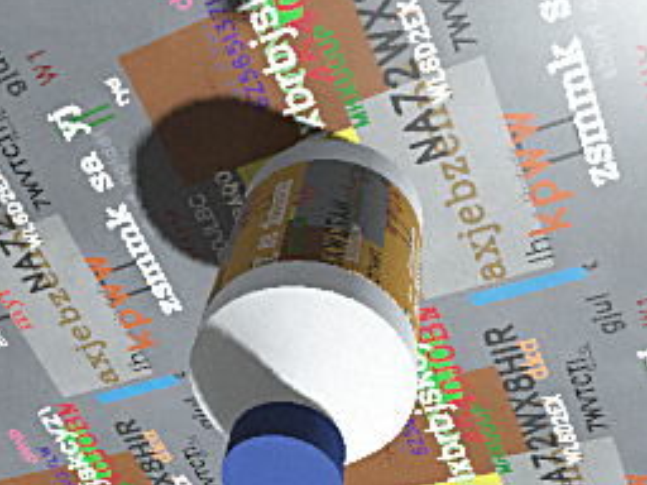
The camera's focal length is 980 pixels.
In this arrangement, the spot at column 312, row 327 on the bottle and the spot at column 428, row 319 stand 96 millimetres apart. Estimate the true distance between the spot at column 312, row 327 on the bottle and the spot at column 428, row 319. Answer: 96 millimetres
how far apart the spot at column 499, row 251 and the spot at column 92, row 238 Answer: approx. 115 millimetres
